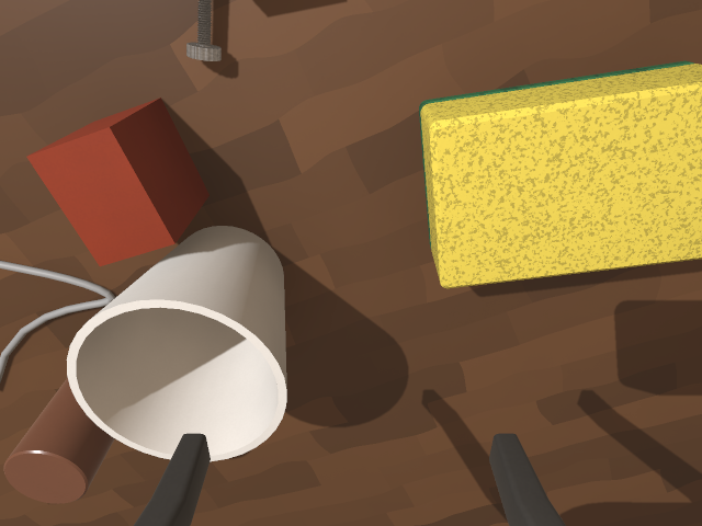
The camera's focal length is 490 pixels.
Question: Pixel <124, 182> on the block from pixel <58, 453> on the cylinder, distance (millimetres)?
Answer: 108

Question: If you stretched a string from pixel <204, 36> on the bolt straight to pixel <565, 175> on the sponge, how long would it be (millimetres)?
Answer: 136

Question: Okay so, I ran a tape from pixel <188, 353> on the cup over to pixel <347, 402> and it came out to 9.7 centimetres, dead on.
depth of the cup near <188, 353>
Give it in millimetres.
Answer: 219

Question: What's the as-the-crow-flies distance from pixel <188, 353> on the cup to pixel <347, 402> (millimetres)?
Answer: 97

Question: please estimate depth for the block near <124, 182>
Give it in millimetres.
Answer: 162

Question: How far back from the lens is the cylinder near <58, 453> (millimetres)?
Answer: 186

